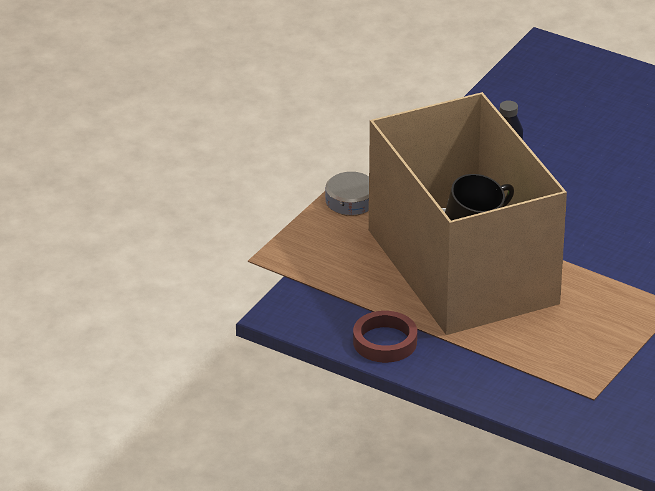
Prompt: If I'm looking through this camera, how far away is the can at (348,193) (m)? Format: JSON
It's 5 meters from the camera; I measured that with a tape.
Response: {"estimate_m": 5}

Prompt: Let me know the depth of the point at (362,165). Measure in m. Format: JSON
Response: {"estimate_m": 6.51}

